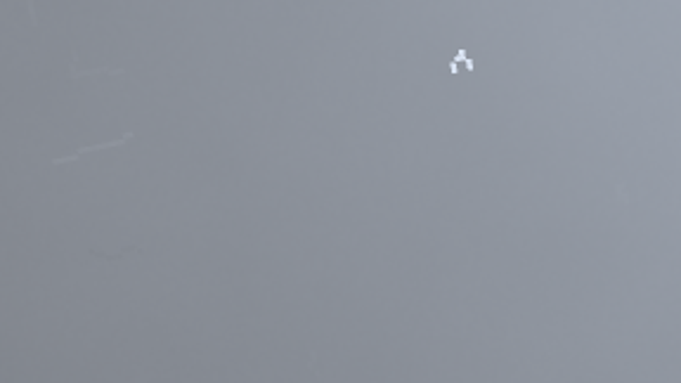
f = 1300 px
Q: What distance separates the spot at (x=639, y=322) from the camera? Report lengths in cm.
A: Estimated at 16.7 centimetres.
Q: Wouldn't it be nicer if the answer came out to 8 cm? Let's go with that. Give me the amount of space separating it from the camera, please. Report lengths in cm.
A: Estimated at 16.7 centimetres.
